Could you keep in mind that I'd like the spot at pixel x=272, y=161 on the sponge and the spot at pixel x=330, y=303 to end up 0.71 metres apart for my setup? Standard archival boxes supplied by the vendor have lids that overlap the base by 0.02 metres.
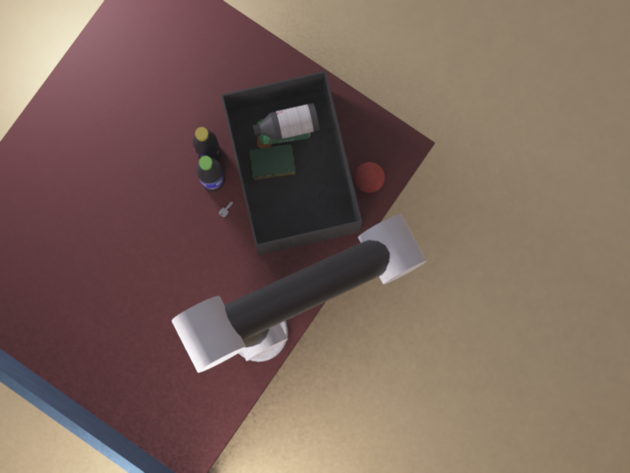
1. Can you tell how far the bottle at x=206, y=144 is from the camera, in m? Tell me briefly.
3.12 metres from the camera.
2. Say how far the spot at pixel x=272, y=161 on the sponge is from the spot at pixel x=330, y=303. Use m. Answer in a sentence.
My estimate is 0.73 metres.
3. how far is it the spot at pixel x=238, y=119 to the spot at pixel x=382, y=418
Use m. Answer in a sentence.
That's roughly 1.05 metres.
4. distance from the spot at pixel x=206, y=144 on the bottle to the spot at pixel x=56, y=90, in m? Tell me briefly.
~0.47 metres
